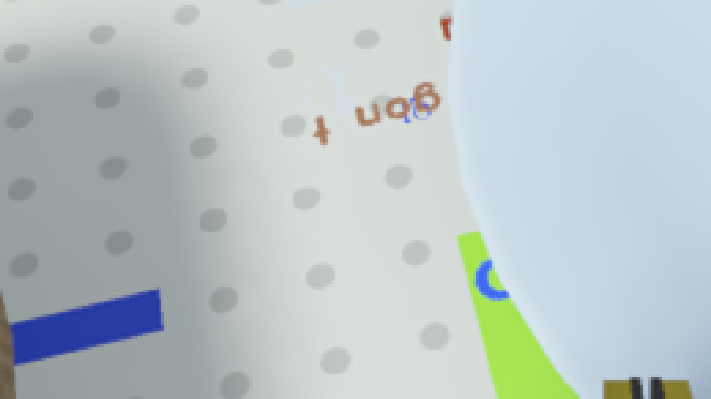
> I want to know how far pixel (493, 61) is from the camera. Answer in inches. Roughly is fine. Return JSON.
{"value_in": 8}
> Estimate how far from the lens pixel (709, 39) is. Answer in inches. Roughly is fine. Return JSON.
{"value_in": 8}
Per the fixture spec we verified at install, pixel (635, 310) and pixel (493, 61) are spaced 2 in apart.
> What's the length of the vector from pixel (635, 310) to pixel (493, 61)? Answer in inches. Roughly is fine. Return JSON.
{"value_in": 2}
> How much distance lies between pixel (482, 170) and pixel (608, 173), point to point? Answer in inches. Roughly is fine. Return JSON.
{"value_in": 1}
